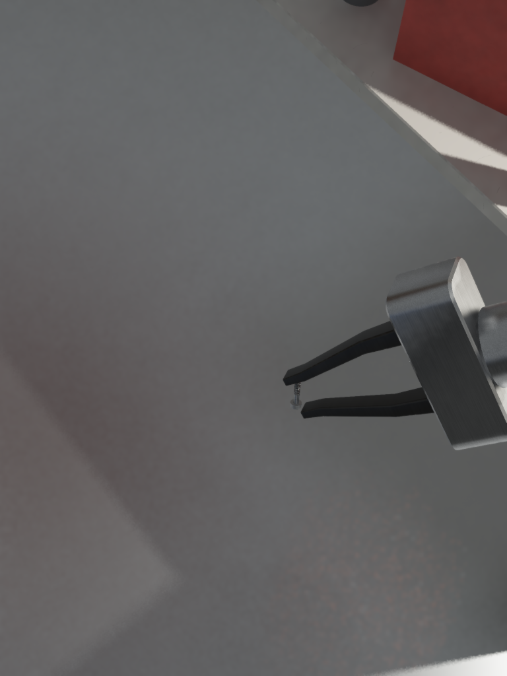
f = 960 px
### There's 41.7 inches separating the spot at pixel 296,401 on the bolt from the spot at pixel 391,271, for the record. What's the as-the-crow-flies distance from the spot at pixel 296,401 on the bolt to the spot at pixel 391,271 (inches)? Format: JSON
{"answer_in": 41.7}

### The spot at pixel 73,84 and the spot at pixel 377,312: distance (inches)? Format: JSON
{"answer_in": 31.3}

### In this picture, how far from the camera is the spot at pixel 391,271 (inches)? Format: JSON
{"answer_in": 71.2}

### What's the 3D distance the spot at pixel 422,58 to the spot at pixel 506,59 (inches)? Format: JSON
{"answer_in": 4.4}

